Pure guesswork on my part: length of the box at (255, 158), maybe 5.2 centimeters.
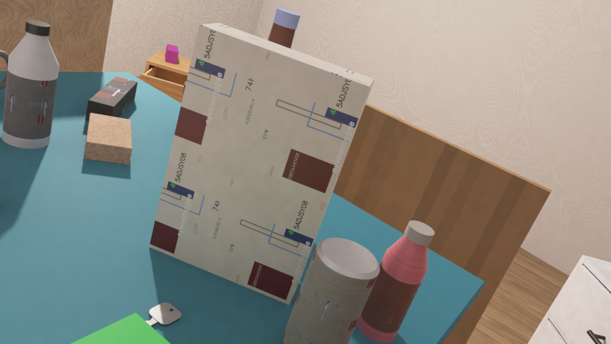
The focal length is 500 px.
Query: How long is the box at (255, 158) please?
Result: 27.6 centimeters
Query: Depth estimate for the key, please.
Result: 50.4 centimeters
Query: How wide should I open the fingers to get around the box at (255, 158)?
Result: 18.4 centimeters
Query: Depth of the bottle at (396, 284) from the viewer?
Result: 54.7 centimeters
